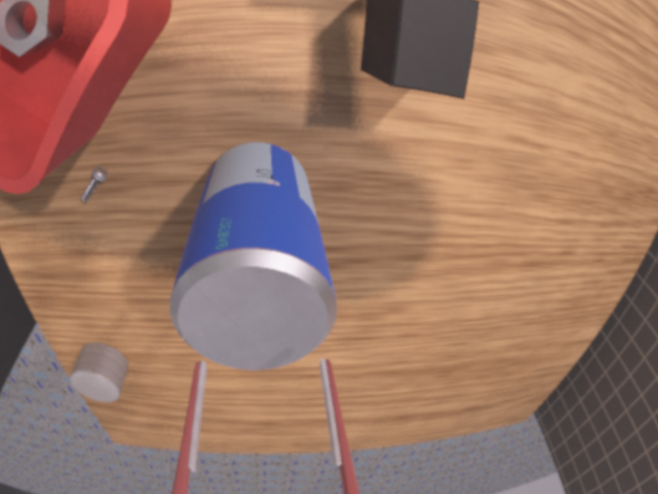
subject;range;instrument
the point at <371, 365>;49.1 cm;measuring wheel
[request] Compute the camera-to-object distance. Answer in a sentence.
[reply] The point at <371, 365> has a depth from the camera of 49.1 cm.
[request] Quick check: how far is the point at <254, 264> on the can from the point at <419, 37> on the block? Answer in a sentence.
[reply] The distance from the point at <254, 264> on the can to the point at <419, 37> on the block is 16.4 cm.
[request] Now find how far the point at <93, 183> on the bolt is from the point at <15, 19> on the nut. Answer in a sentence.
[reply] The straight-line distance between the point at <15, 19> on the nut and the point at <93, 183> on the bolt is 16.9 cm.
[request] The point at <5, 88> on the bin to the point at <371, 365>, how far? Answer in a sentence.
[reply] The direct distance between the point at <5, 88> on the bin and the point at <371, 365> works out to 54.3 cm.
